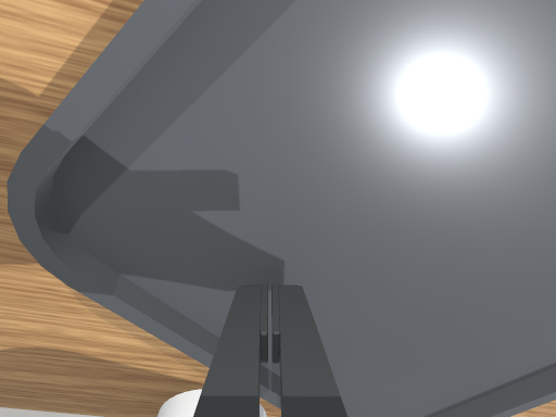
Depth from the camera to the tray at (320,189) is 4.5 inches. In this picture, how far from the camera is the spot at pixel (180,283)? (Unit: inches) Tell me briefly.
The depth is 5.3 inches.
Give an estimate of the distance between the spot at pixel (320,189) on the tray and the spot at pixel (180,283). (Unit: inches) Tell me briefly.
It comes to 2.6 inches.
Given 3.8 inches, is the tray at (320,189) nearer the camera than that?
no
